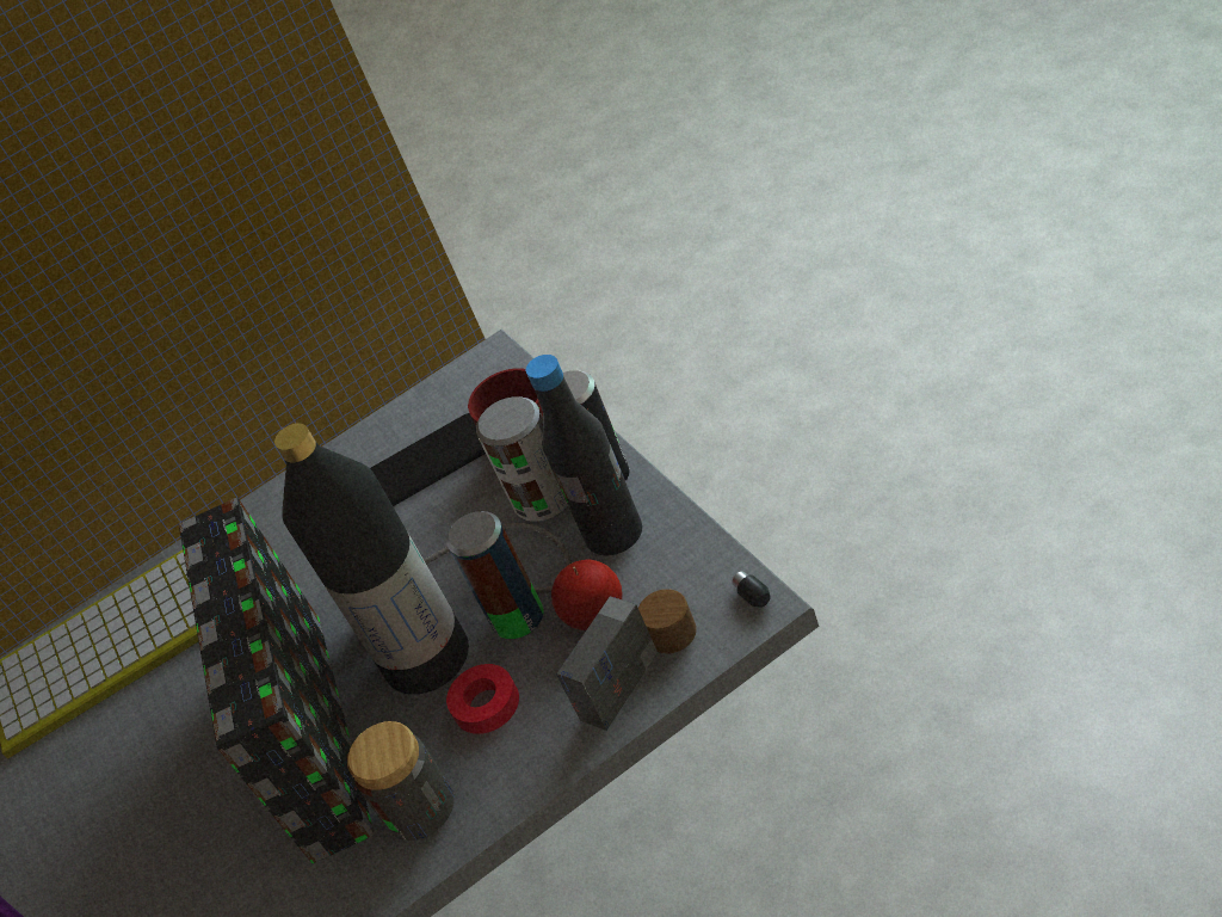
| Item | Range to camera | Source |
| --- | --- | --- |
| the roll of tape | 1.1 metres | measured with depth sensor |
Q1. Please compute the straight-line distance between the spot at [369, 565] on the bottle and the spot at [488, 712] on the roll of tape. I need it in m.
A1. around 0.14 m

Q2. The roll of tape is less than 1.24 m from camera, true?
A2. yes

